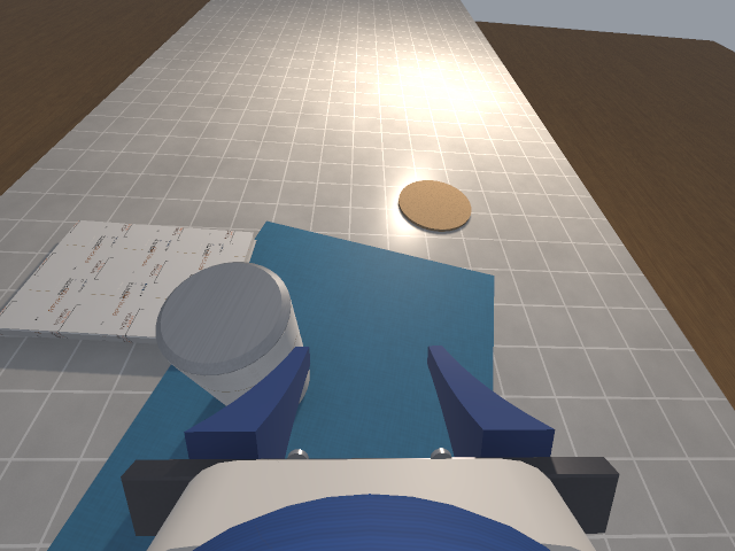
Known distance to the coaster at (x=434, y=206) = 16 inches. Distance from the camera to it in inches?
16
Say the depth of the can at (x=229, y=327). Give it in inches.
6
